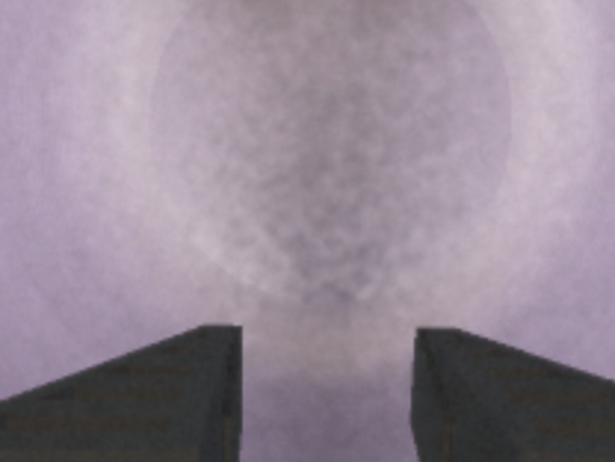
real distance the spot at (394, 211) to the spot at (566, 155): 3.5 centimeters.
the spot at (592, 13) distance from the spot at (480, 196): 4 centimeters.
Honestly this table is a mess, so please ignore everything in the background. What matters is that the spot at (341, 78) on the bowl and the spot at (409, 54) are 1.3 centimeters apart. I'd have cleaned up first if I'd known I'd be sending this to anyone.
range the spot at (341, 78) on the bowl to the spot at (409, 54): 1.3 centimeters.
